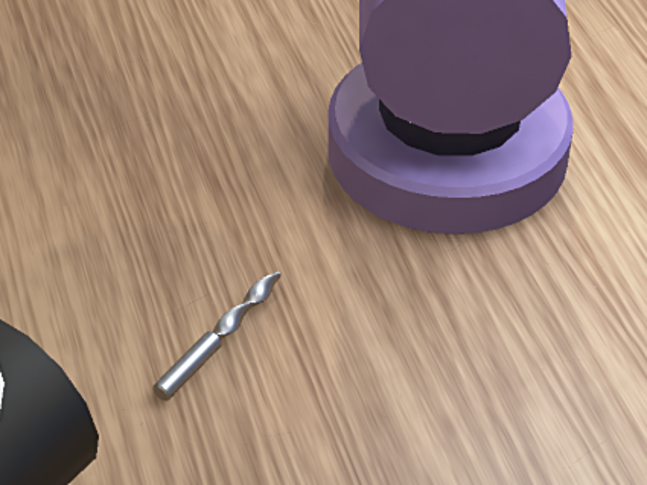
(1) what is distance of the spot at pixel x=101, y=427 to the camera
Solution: 726mm
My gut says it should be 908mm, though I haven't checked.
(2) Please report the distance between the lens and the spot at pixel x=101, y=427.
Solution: 726mm
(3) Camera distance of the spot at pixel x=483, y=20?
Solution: 733mm
